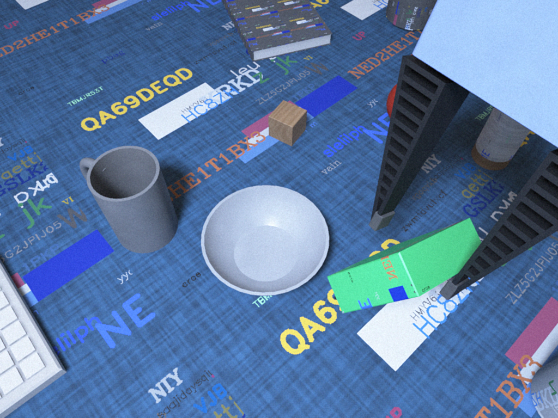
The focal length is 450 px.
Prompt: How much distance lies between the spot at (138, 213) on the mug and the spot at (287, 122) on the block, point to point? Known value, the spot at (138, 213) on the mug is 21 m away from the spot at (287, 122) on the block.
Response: 21 m can't be right. It looks like about 21 cm.

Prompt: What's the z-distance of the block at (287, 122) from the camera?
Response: 53 cm

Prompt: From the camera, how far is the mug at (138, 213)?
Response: 41 cm

